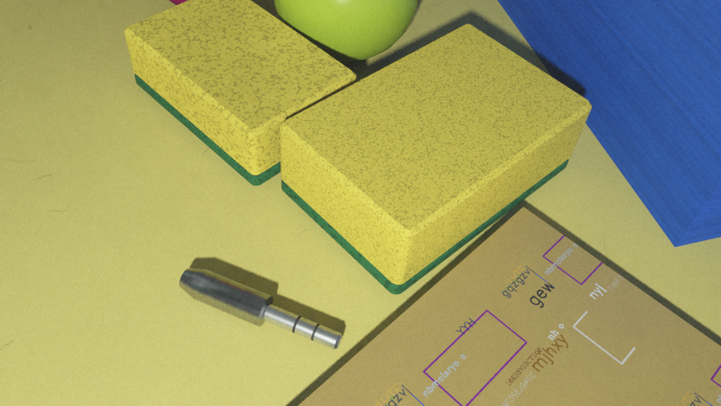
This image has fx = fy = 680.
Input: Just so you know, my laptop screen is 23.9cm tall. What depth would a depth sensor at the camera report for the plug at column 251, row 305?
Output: The plug at column 251, row 305 sits about 24.5cm away.
